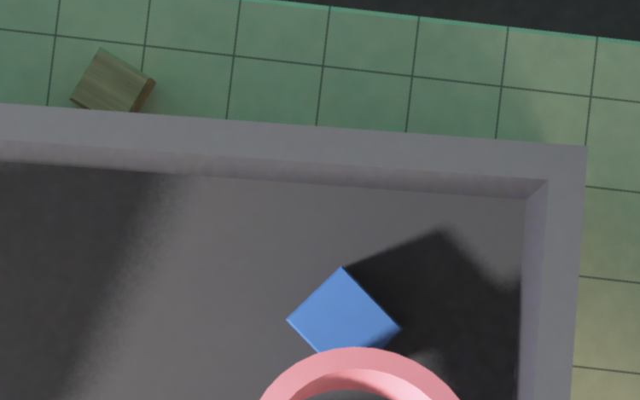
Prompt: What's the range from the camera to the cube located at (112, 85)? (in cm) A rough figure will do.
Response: 118cm

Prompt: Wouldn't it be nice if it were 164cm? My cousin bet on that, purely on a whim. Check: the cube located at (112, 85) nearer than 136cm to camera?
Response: Yes

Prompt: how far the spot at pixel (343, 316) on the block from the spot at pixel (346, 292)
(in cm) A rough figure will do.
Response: 1cm

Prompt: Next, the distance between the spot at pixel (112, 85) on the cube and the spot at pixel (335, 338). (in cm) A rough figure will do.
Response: 14cm

